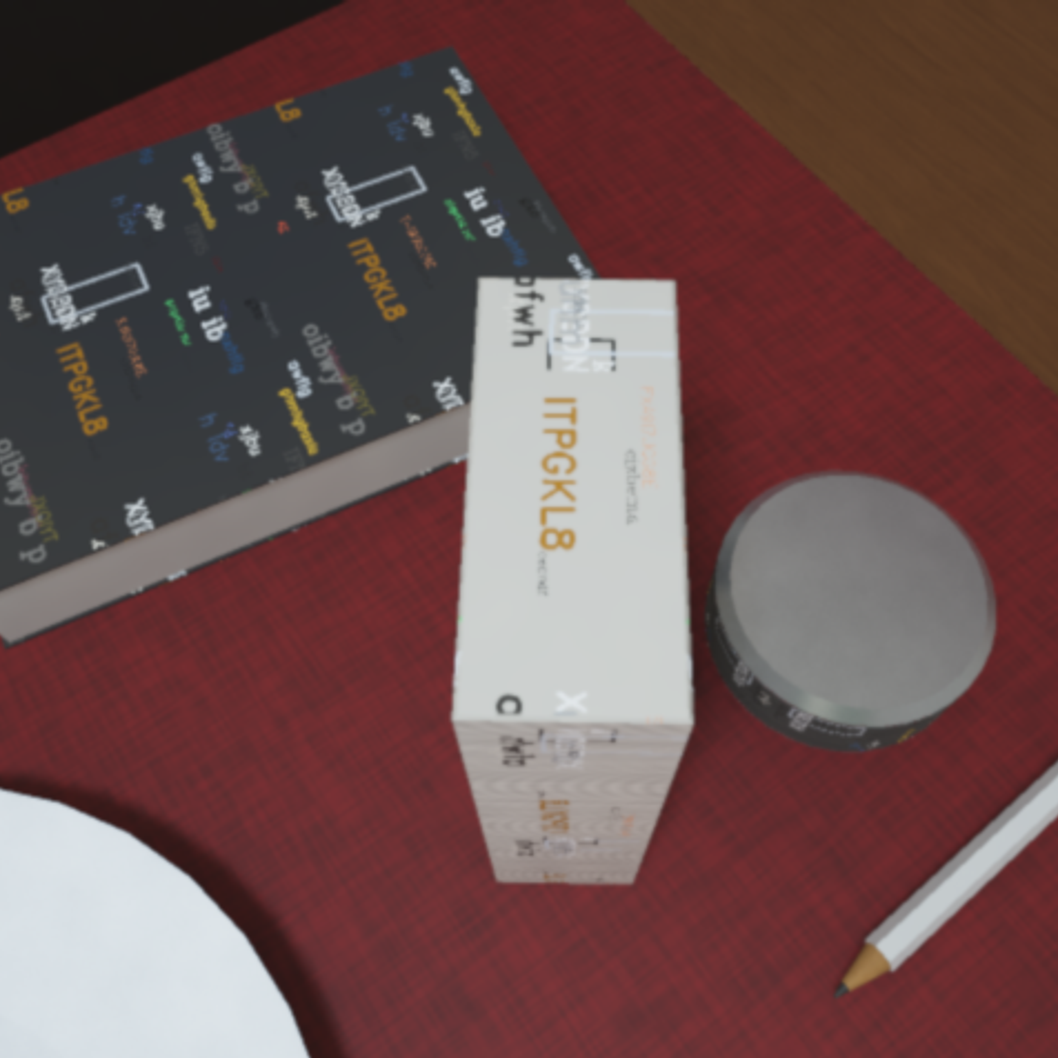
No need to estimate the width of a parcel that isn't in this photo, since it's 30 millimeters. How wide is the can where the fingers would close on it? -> around 82 millimeters
